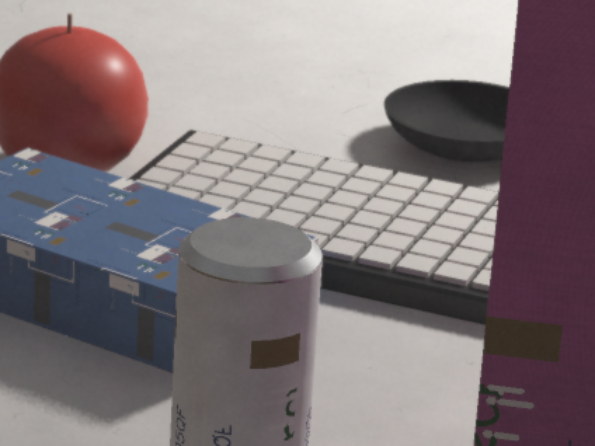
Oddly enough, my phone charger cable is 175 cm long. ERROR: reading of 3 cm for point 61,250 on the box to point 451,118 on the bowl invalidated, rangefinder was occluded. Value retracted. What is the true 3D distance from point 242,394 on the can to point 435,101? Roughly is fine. About 52 cm apart.
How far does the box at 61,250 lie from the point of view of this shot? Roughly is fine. 113 cm.
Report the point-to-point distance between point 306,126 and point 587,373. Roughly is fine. About 59 cm.
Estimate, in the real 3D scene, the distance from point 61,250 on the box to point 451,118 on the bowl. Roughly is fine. Straight line: 35 cm.
